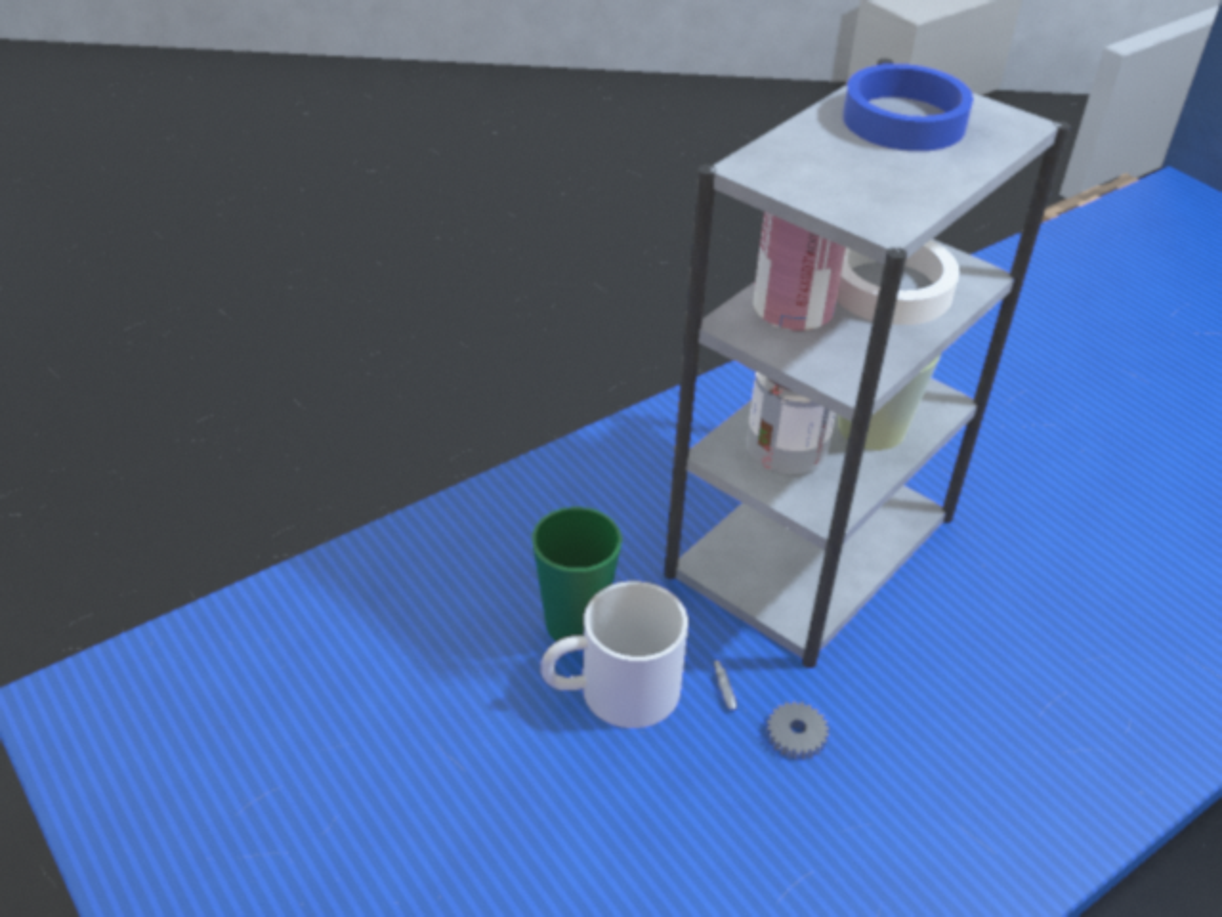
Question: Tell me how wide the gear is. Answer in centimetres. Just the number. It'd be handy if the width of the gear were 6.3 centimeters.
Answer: 4.9

